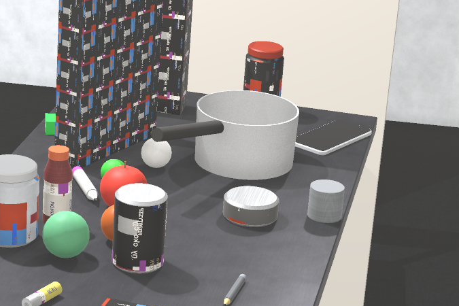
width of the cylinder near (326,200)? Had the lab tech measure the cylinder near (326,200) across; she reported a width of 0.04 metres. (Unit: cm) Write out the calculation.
Actual span = 4.0 cm (your figure)
Answer: 4.0 cm
